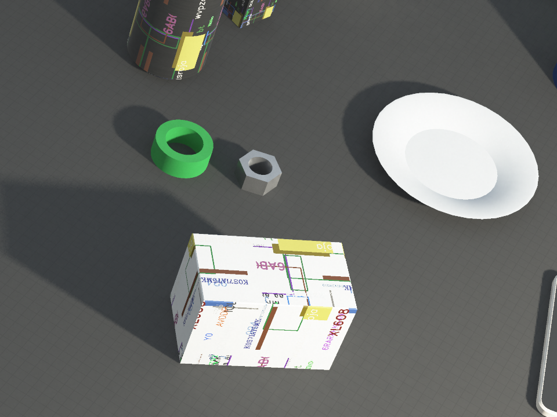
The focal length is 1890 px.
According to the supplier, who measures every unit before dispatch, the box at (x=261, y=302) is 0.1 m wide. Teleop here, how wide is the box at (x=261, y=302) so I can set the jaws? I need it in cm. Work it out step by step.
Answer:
Real size ≈ 10.0 cm (given)
There's nothing to calculate: the width is 10.0 cm.
